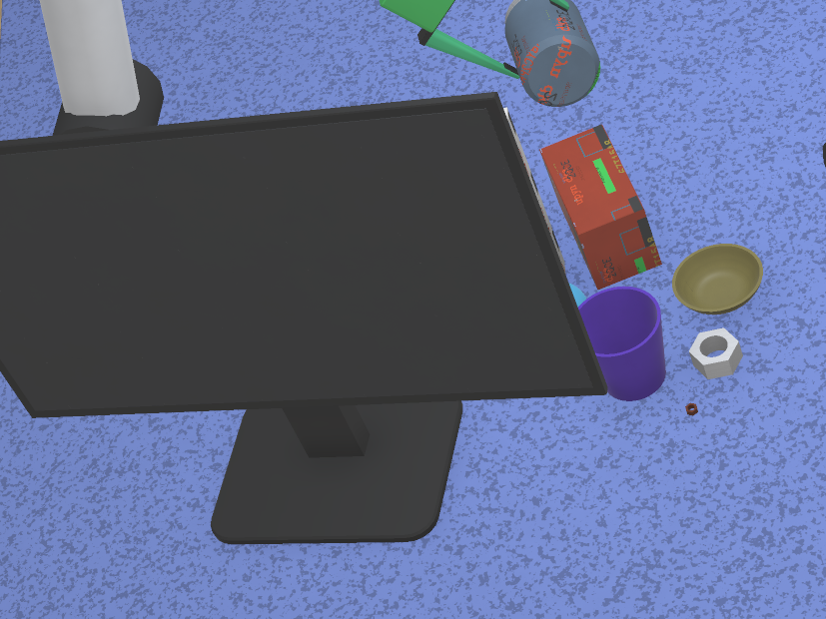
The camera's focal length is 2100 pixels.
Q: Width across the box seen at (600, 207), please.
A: 0.07 meters
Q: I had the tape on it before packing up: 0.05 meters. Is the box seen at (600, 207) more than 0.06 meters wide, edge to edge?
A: no
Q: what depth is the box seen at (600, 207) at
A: 1.44 meters
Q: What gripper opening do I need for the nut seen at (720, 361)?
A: 0.03 meters
